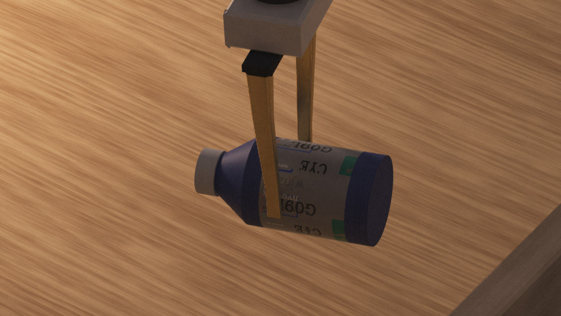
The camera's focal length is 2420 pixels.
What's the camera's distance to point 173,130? Roughly 7.1 feet
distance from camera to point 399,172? Roughly 6.9 feet
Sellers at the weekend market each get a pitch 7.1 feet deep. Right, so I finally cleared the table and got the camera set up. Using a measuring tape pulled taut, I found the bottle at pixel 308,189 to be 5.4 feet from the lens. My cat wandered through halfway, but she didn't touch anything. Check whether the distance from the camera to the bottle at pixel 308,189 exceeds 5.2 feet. Yes
